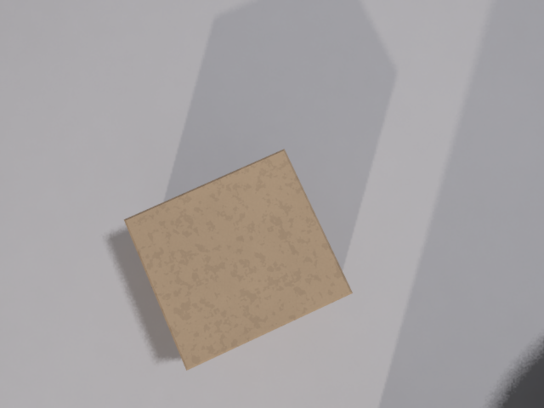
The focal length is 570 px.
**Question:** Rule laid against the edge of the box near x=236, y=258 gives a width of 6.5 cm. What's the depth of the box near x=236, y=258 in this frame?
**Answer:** 20.9 cm from the camera.

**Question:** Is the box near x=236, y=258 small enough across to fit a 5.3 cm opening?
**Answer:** Nope

